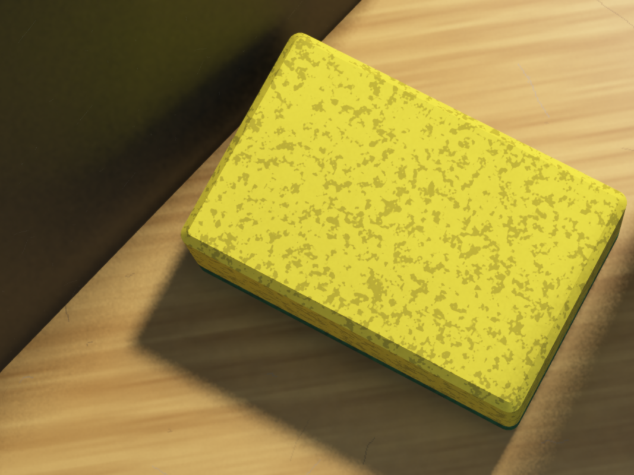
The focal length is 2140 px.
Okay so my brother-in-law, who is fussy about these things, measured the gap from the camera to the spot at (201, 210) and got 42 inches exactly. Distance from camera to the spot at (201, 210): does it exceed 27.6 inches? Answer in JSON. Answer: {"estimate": true}
